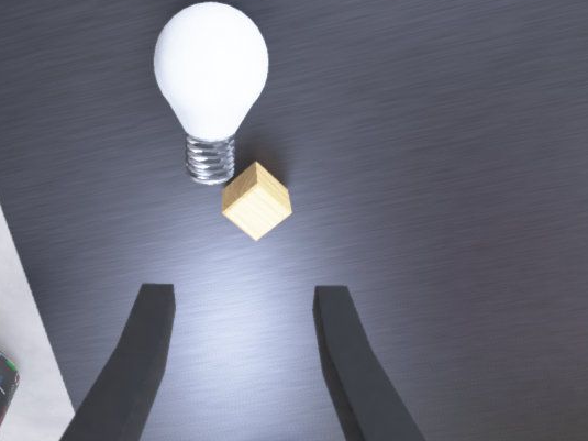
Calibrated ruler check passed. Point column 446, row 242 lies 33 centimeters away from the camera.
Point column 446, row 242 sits 33 centimeters from the camera.
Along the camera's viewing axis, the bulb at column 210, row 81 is 19.5 centimeters out.
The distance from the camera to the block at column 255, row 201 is 26.2 centimeters.
